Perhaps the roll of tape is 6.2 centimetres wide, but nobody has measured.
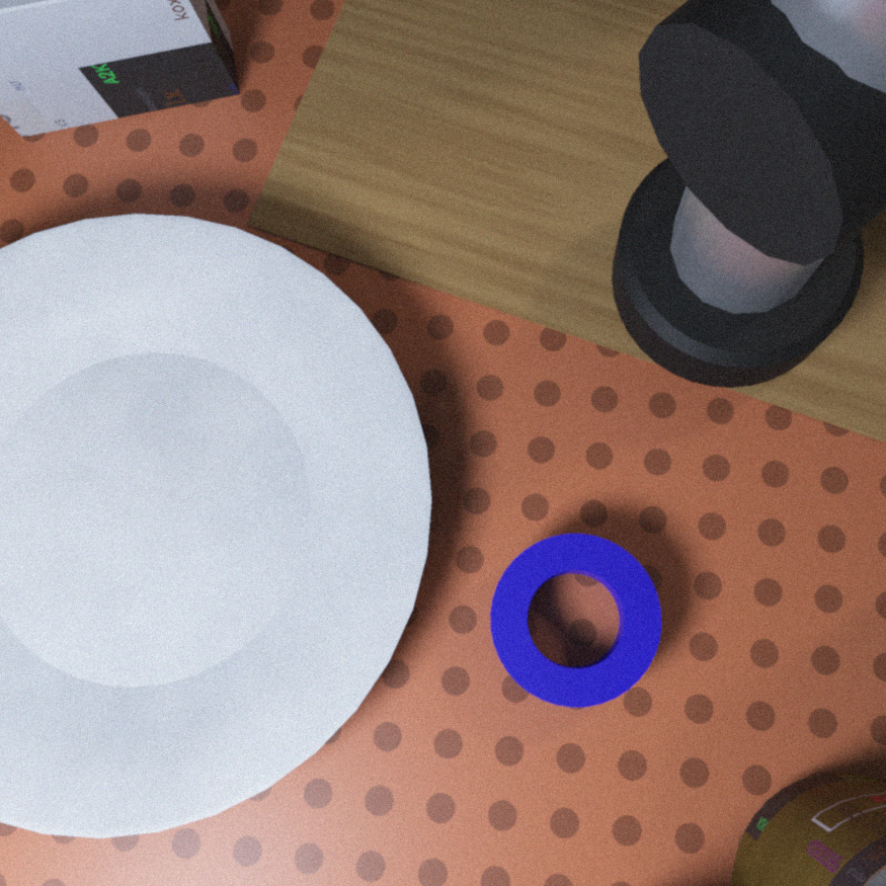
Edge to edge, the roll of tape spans 5.6 centimetres.
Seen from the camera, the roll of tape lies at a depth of 31.7 centimetres.
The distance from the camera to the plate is 34.3 centimetres.
